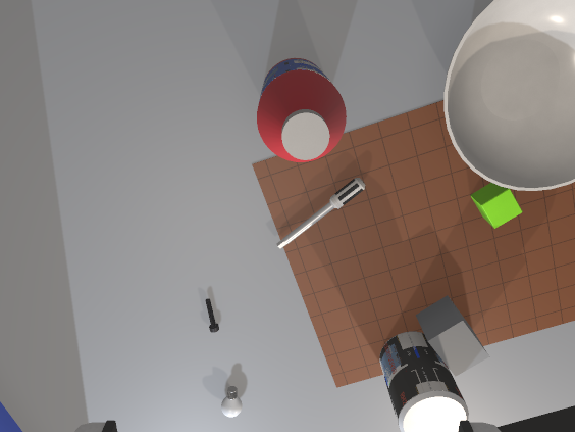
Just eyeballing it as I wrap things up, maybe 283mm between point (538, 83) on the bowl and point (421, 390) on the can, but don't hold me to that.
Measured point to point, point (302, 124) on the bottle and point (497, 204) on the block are 289mm apart.
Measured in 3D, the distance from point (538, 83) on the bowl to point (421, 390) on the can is 331mm.
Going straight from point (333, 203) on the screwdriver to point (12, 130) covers 336mm.
